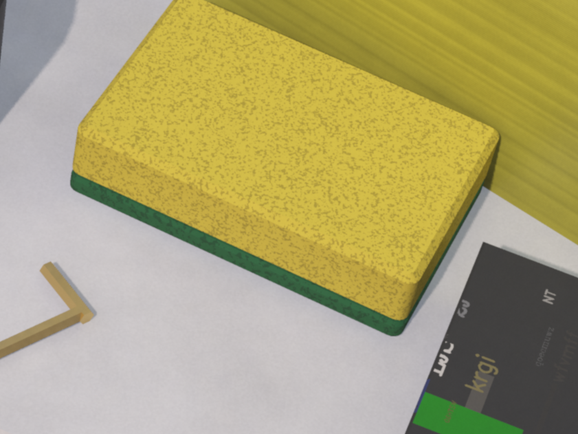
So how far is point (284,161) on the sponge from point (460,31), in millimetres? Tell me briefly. From point (284,161) on the sponge to point (460,31) it is 60 millimetres.
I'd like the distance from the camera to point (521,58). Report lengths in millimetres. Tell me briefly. The depth of point (521,58) is 624 millimetres.
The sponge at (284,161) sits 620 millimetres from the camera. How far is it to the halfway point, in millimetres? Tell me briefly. That comes to 310 millimetres.
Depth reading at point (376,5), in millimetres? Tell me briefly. The depth of point (376,5) is 645 millimetres.
